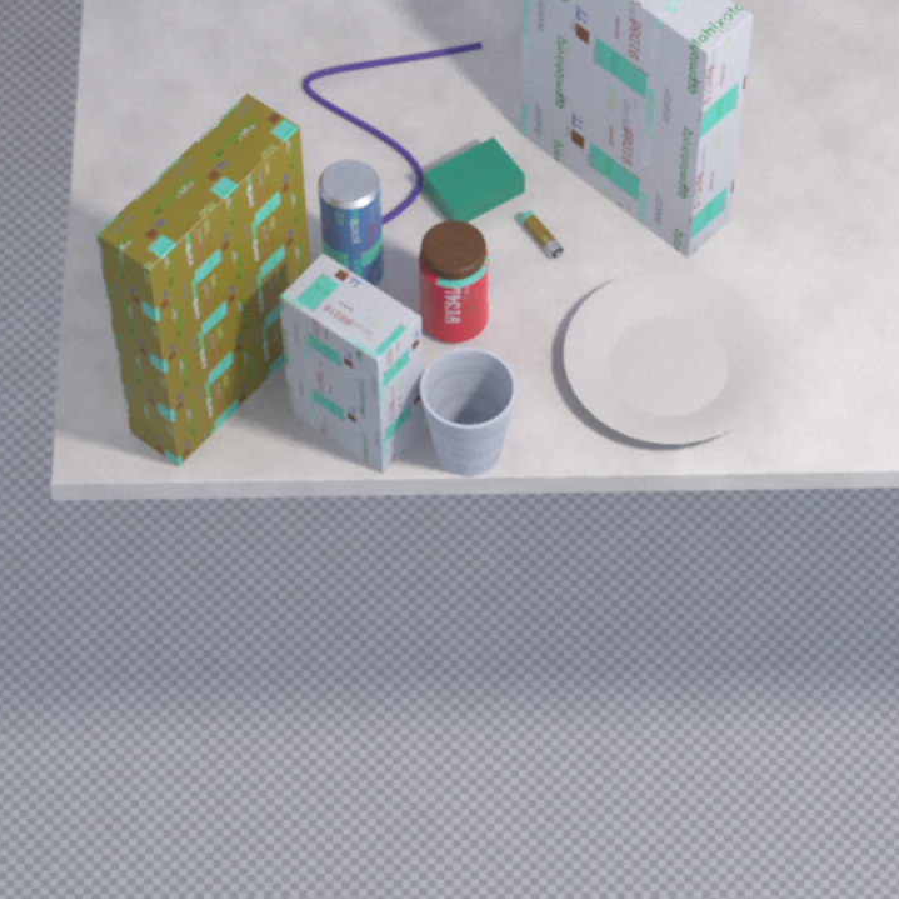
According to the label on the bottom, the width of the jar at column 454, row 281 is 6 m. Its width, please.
I think there's been a mix-up: it looks like 6 cm, not 6 m.
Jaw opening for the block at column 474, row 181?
6 cm
